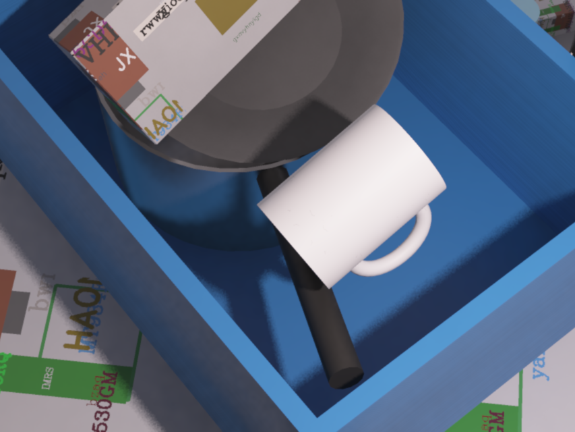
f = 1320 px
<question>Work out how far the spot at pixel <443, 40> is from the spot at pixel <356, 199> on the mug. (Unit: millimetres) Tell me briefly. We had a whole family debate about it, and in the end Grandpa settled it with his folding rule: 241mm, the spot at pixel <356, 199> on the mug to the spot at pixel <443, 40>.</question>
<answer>It comes to 241mm.</answer>
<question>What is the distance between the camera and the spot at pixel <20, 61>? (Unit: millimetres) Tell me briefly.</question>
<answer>It's 960mm away.</answer>
